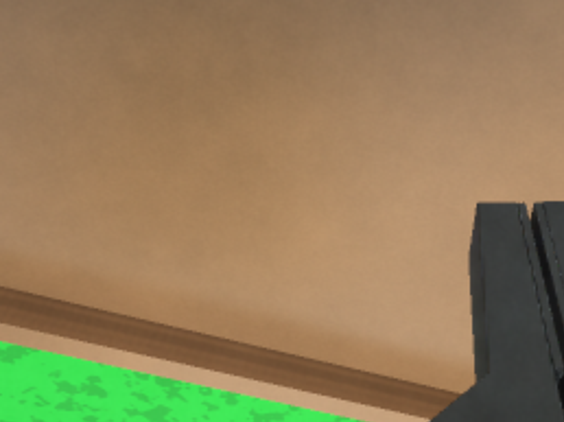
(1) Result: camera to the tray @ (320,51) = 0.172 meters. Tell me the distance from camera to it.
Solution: 0.172 meters
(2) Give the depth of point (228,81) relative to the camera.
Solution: 0.179 meters
